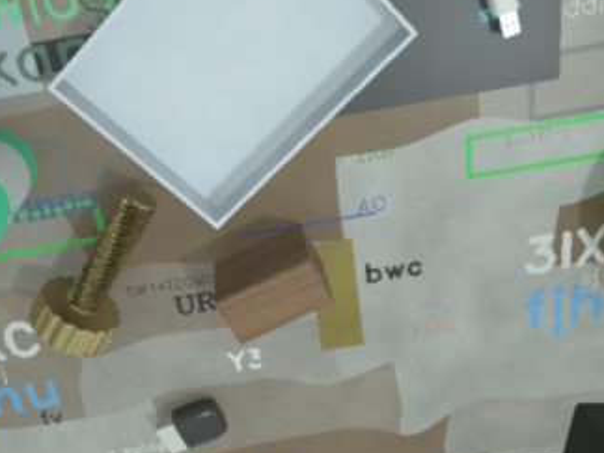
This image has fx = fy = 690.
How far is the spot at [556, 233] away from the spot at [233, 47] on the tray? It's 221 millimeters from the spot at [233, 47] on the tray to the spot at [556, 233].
221 millimeters
